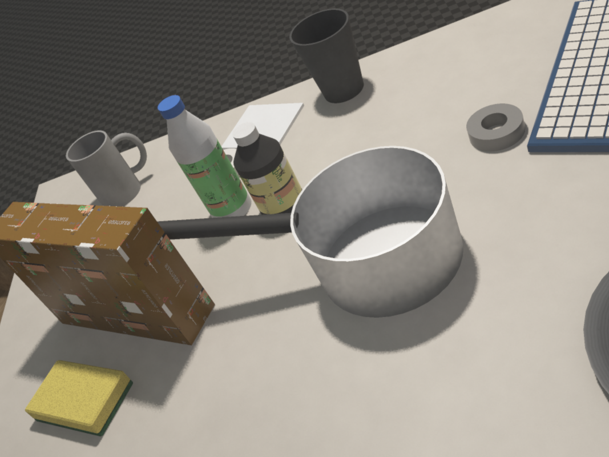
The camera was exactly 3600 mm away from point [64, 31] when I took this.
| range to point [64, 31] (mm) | 3600 |
